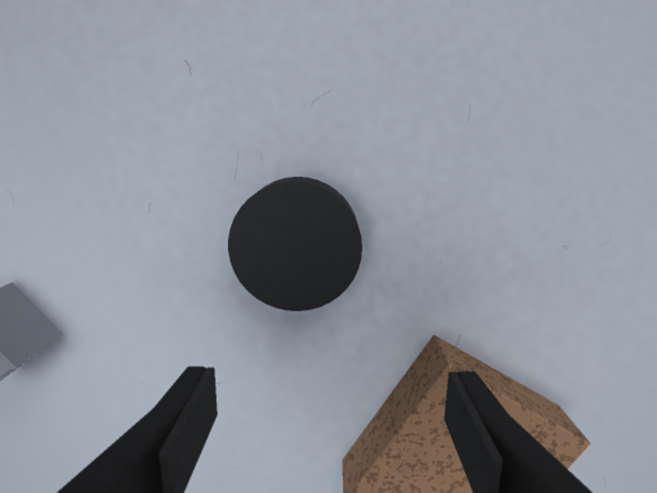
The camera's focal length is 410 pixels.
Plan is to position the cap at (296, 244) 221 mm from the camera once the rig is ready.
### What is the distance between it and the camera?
161 mm

